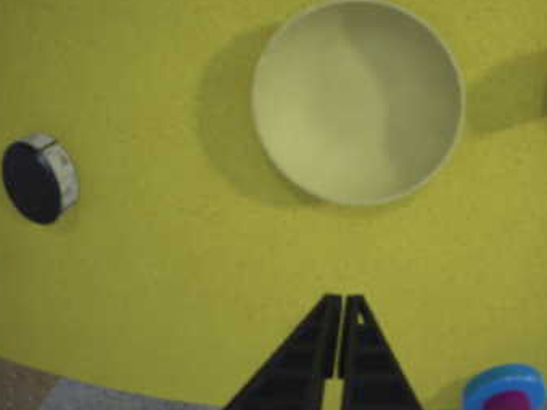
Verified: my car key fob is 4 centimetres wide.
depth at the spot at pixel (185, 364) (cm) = 47
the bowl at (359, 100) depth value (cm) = 28
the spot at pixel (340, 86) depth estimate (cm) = 28
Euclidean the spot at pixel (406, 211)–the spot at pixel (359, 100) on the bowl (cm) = 9
